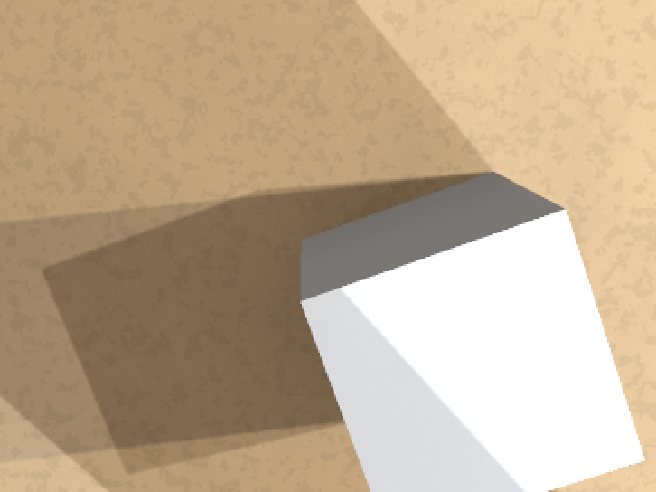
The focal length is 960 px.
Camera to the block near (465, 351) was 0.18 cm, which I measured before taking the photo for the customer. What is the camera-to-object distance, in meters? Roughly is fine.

Roughly 0.18 m. The 0.18 cm figure must have the wrong number or unit.

